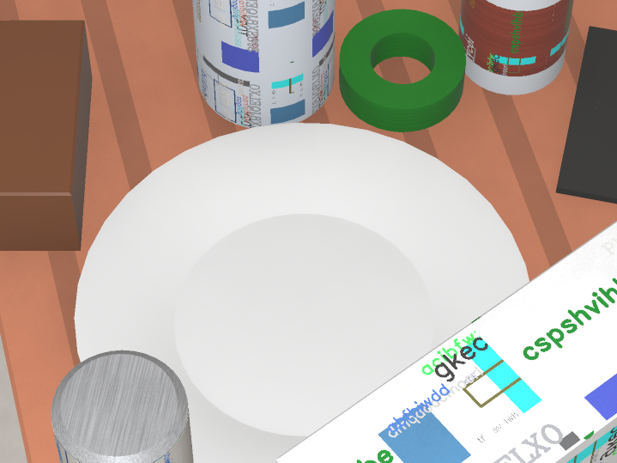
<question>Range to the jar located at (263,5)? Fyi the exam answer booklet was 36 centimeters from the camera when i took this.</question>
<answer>98.8 centimeters</answer>
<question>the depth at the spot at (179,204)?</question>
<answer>103.6 centimeters</answer>
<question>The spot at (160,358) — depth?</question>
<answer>99.4 centimeters</answer>
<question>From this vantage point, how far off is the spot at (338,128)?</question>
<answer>105.5 centimeters</answer>
